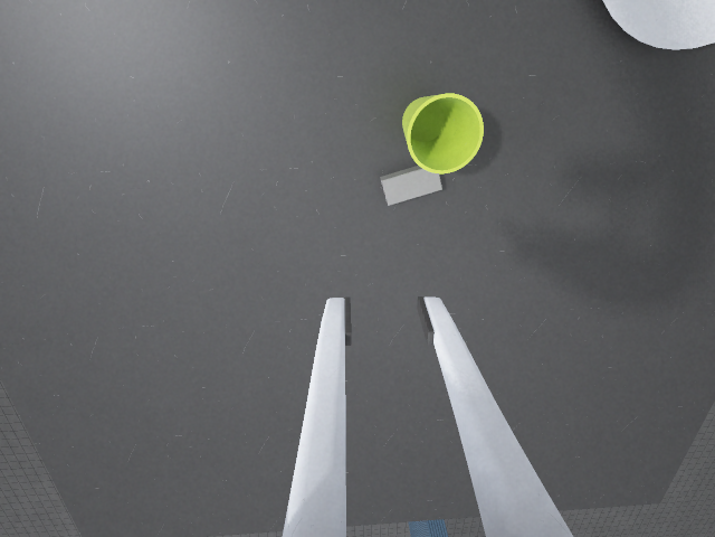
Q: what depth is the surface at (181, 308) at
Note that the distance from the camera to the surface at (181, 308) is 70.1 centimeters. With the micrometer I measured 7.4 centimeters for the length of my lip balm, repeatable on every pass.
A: 70.1 centimeters
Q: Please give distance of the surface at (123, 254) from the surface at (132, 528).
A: 70.7 centimeters
